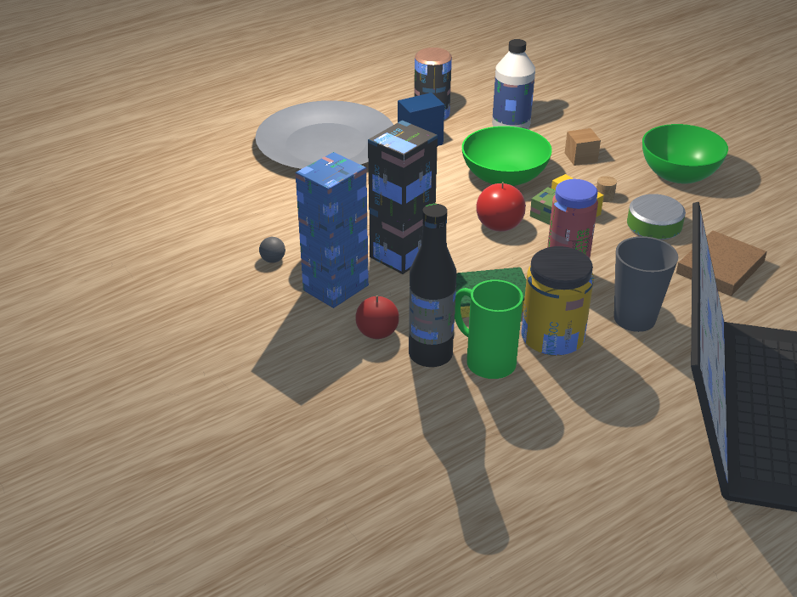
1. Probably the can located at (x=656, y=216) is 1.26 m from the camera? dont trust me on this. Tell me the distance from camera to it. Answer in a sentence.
The distance from the camera to the can located at (x=656, y=216) is 1.61 m.
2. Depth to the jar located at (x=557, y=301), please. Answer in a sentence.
The depth at the jar located at (x=557, y=301) is 1.36 m.
